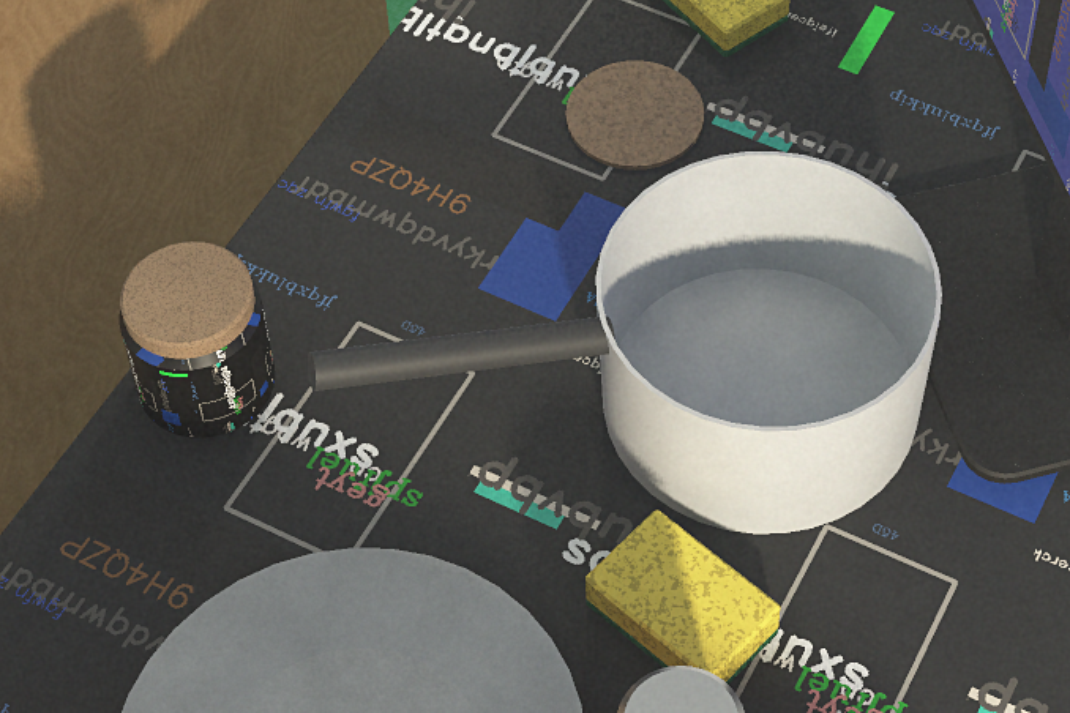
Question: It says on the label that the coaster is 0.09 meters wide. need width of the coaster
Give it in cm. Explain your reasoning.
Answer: Real span = 9.0 cm, as given
So the width is 9.0 cm.
